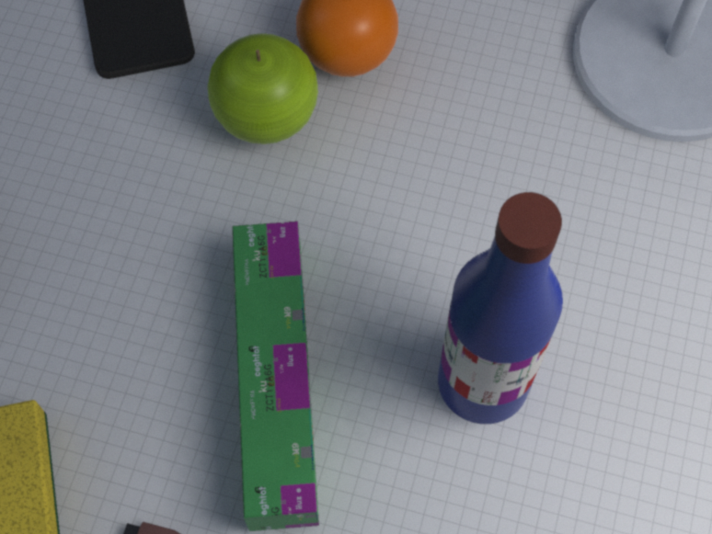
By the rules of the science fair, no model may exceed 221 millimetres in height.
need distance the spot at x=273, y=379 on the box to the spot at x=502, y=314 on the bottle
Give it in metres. 0.177
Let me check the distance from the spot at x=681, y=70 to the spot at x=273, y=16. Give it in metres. 0.304
